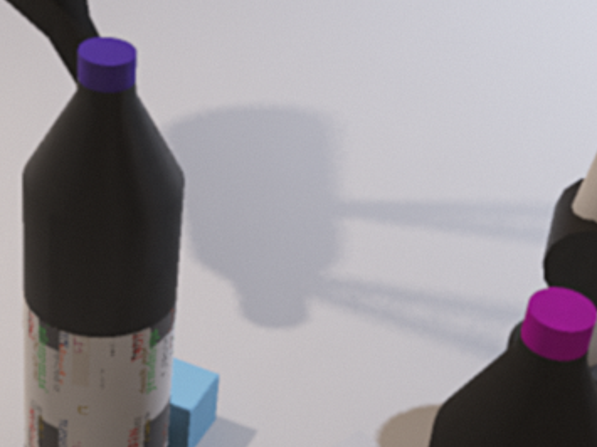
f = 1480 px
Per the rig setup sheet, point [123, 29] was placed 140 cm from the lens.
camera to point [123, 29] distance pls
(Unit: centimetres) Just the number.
140
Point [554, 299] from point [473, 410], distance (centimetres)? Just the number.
6.1
